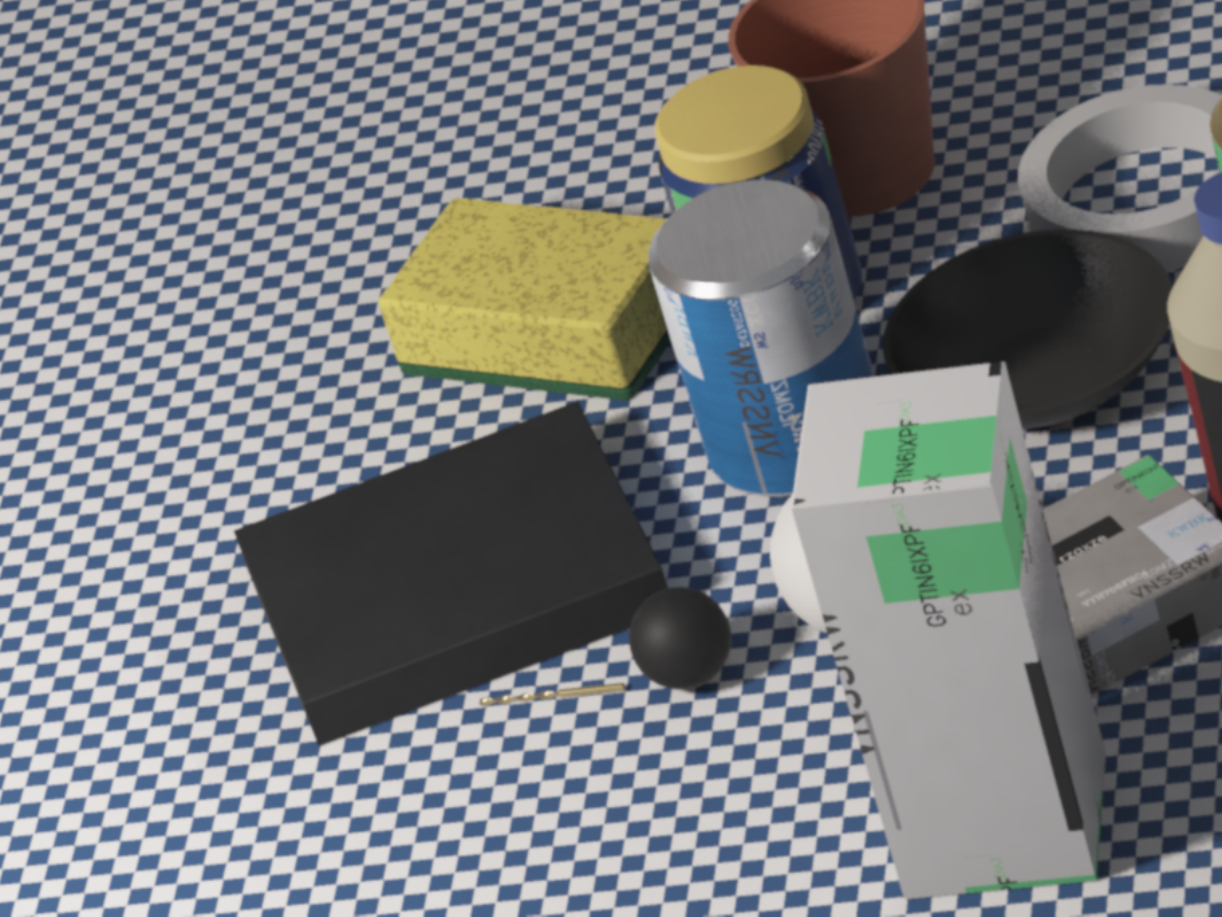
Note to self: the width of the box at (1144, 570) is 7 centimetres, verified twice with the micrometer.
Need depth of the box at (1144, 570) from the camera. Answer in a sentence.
The distance from the camera to the box at (1144, 570) is 240 centimetres.
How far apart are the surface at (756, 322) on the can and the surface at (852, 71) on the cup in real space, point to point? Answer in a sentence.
A straight line from the surface at (756, 322) on the can to the surface at (852, 71) on the cup would be 18 centimetres long.
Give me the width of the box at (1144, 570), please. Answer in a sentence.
The width across the box at (1144, 570) works out to 7 centimetres.
